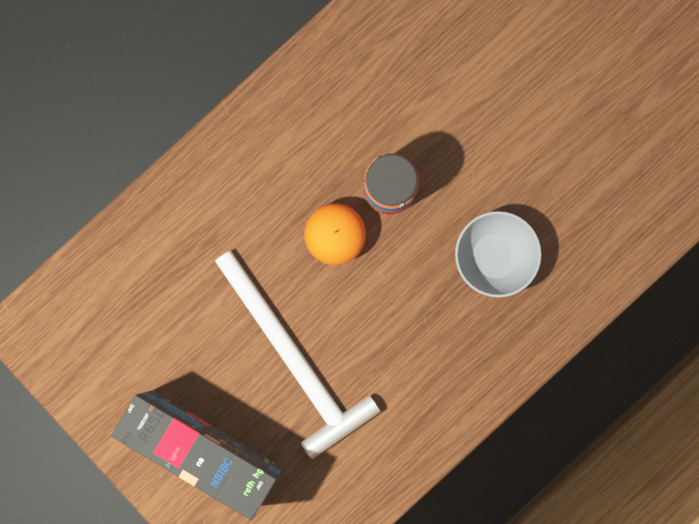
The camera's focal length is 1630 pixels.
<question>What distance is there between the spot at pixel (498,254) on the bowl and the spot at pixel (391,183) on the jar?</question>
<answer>The distance from the spot at pixel (498,254) on the bowl to the spot at pixel (391,183) on the jar is 0.21 metres.</answer>
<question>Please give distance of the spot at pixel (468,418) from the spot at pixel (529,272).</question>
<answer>A string stretched from the spot at pixel (468,418) to the spot at pixel (529,272) would measure 0.21 metres.</answer>
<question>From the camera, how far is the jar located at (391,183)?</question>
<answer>The scene depth at the jar located at (391,183) is 2.04 metres.</answer>
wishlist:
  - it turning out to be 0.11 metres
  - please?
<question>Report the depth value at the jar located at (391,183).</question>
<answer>The jar located at (391,183) sits 2.04 metres from the camera.</answer>
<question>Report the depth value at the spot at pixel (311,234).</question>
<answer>The distance from the camera to the spot at pixel (311,234) is 2.1 metres.</answer>
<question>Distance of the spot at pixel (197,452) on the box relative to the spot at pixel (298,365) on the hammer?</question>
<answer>The direct distance between the spot at pixel (298,365) on the hammer and the spot at pixel (197,452) on the box works out to 0.21 metres.</answer>
